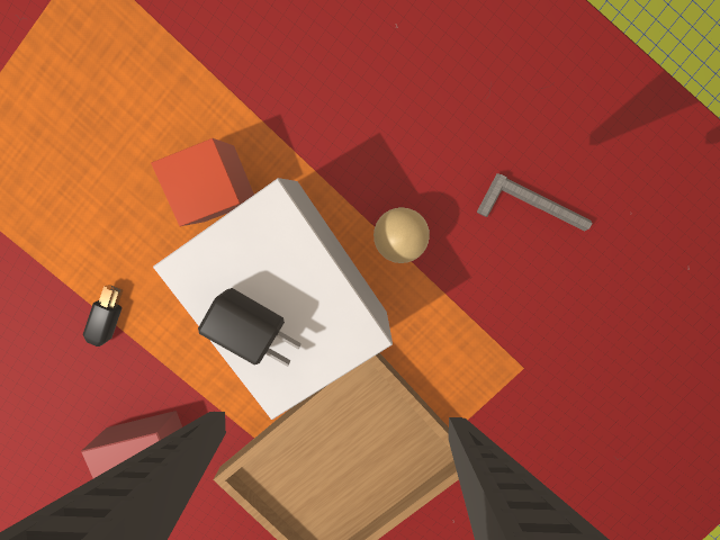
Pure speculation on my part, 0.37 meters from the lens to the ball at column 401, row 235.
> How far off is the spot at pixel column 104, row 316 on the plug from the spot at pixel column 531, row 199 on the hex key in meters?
approx. 0.335 metres
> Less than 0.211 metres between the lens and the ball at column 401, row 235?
nope
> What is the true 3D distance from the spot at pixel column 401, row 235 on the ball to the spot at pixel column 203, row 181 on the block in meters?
approx. 0.134 metres
